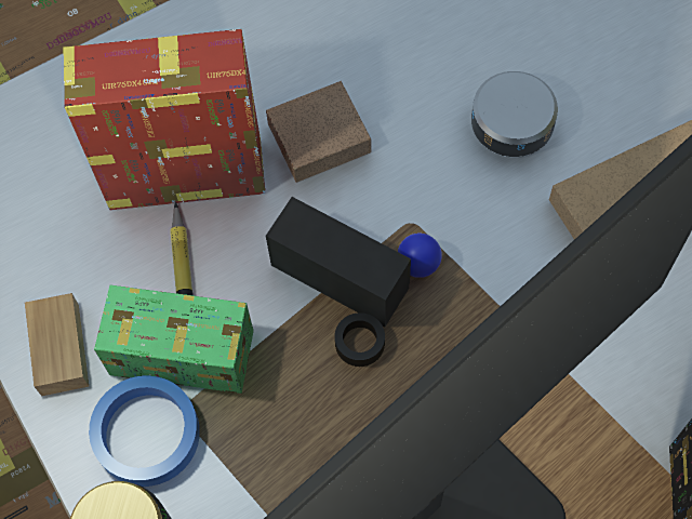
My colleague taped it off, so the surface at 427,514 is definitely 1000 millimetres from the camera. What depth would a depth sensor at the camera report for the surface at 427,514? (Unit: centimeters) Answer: 100cm
